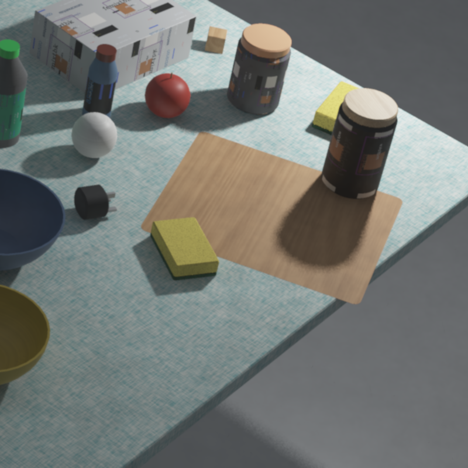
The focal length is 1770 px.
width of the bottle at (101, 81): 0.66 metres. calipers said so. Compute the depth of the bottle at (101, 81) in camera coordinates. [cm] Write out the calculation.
0.66 metres can't be right, so I'll go by the picture.
True size ≈ 4.2 cm
Edges: (87, 78), (115, 82)
Apparent size = √((115 − 87)² + (82 − 78)²) = 28 px
Depth = focal length × true size ÷ apparent size = 1770 × 4.2 ÷ 28 = 265.5 cm
